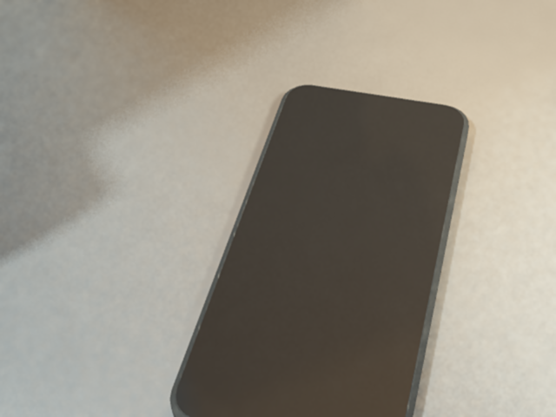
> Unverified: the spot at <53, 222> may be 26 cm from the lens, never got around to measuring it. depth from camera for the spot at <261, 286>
29.6 cm
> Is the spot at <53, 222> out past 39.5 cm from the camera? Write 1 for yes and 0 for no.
0
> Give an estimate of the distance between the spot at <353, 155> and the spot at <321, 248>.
4.3 cm
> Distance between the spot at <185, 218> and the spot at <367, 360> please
8.8 cm
